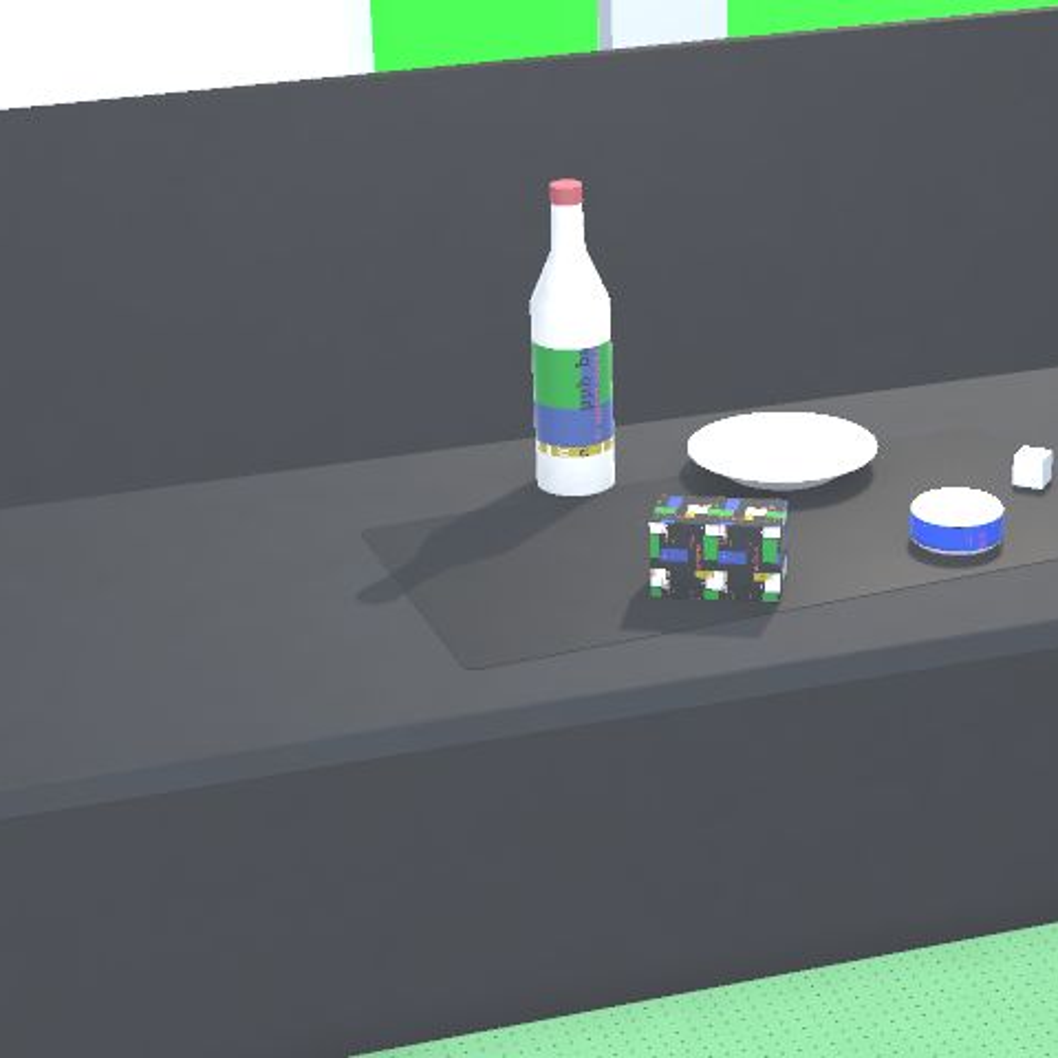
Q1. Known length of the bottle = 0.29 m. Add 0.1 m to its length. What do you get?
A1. 0.39 m

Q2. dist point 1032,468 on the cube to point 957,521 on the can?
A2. 0.17 m

